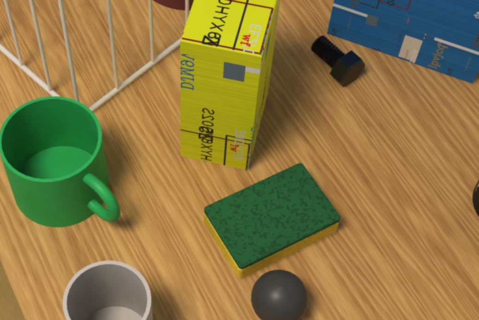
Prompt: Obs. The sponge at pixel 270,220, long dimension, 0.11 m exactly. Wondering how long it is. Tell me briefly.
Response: It's 0.11 m long.

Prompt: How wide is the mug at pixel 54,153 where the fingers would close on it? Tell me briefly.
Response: 0.088 m

